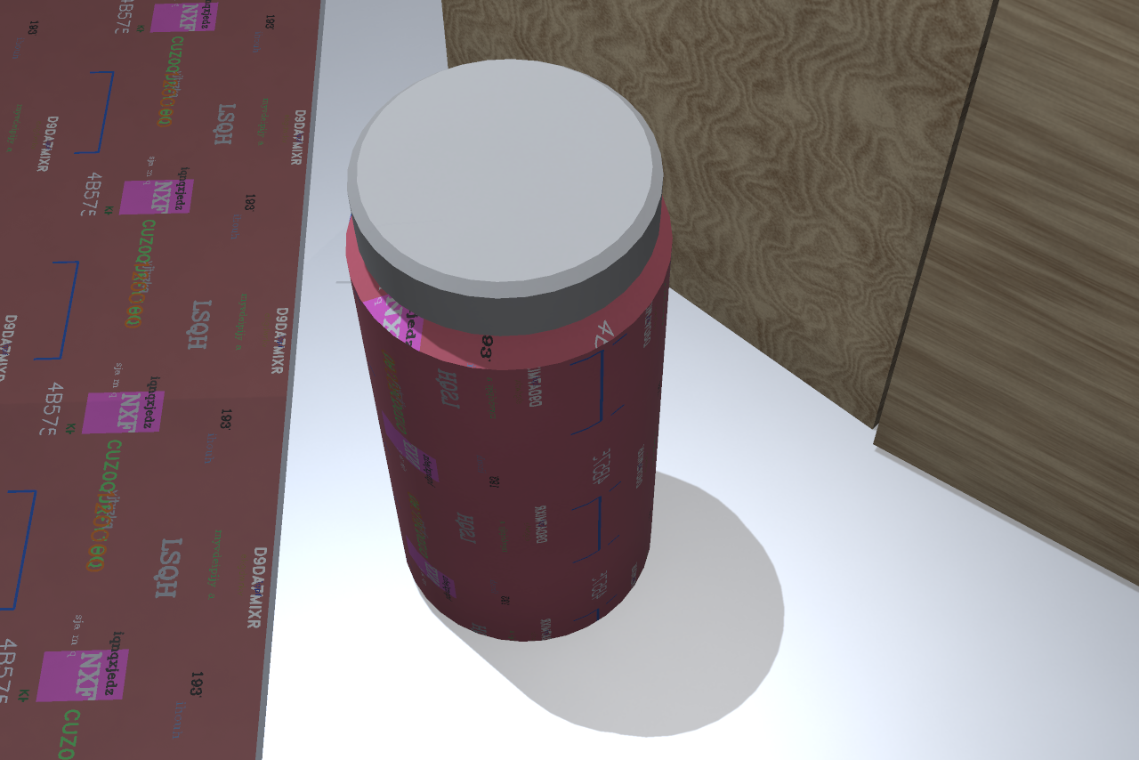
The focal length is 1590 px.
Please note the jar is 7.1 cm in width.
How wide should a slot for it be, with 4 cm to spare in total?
11.1 cm
